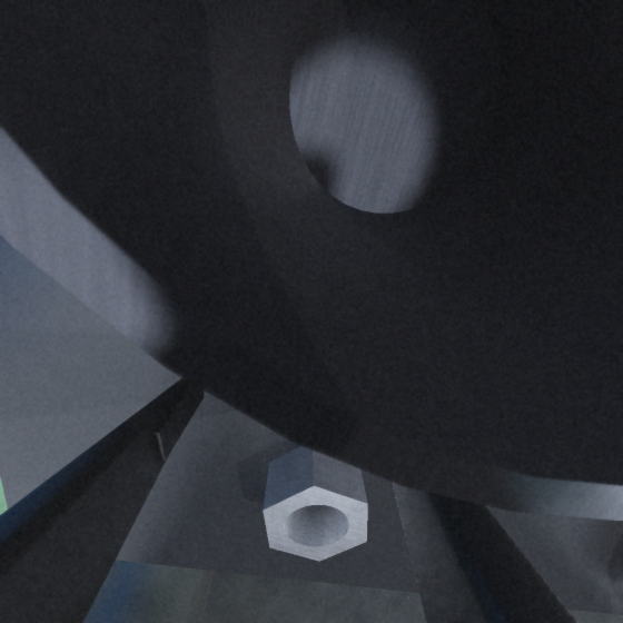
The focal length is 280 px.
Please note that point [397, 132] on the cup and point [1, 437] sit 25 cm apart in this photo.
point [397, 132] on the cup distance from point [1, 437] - 25 cm.
